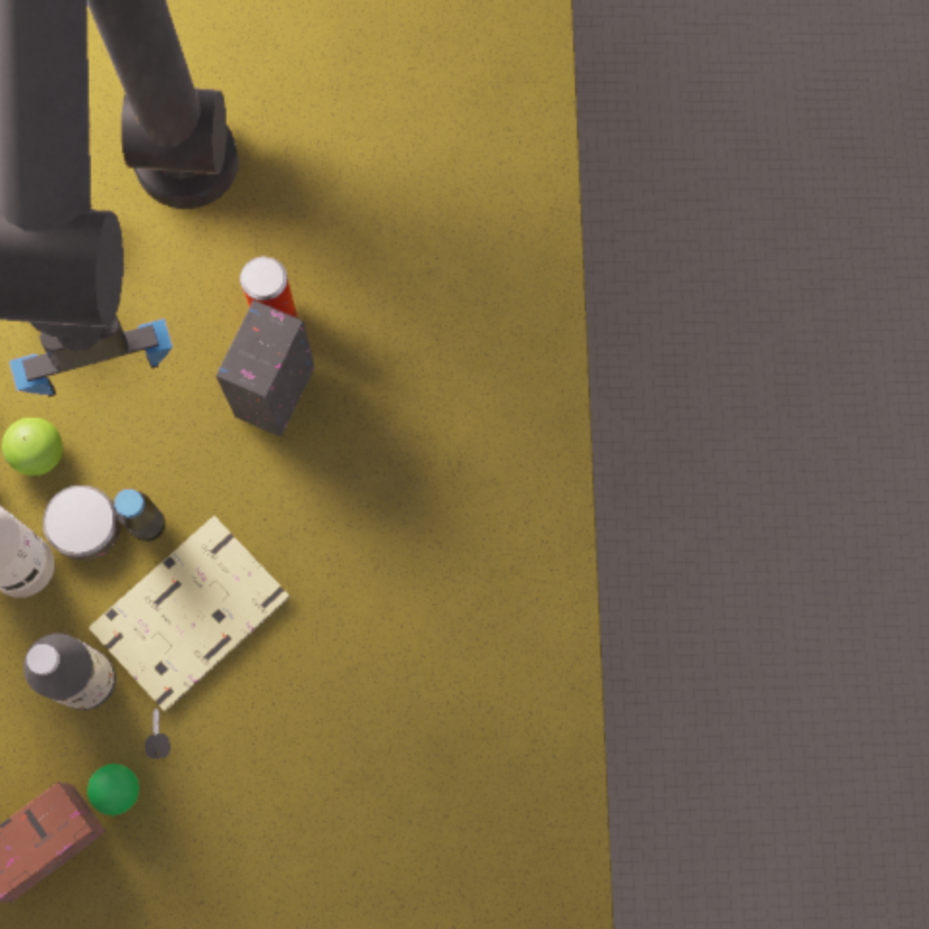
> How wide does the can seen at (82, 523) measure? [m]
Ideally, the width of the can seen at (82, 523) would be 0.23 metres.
0.09
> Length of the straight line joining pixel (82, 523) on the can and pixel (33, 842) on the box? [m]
0.36
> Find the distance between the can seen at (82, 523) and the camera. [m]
1.78
